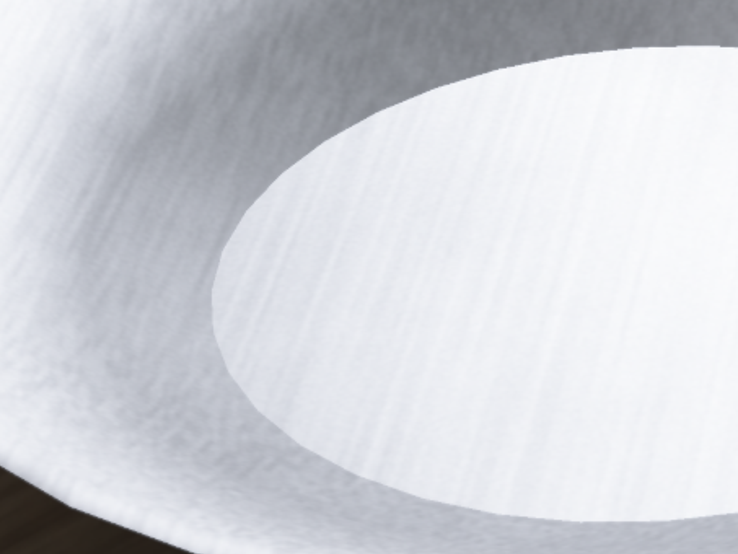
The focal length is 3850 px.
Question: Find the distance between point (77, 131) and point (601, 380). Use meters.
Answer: 0.072

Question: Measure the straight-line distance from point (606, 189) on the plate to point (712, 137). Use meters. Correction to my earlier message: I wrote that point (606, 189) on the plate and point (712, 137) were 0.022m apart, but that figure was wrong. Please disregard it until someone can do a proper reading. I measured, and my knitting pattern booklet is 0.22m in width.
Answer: 0.016

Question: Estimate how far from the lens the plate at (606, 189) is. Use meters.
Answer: 0.426

